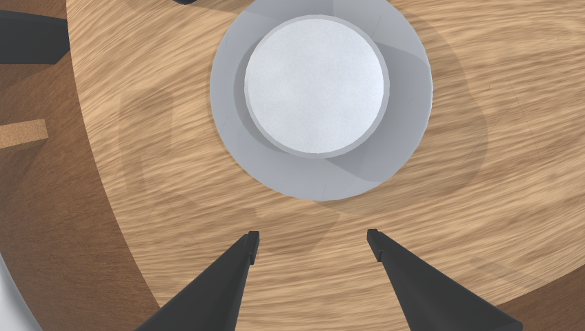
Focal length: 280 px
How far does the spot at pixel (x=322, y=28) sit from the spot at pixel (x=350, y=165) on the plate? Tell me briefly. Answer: roughly 9 cm
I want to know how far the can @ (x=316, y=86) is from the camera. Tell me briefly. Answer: Looks like 15 cm.
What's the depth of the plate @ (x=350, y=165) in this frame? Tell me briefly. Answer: Estimated at 18.5 cm.
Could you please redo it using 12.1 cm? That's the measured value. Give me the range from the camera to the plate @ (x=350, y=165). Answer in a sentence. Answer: It's 12.1 cm.
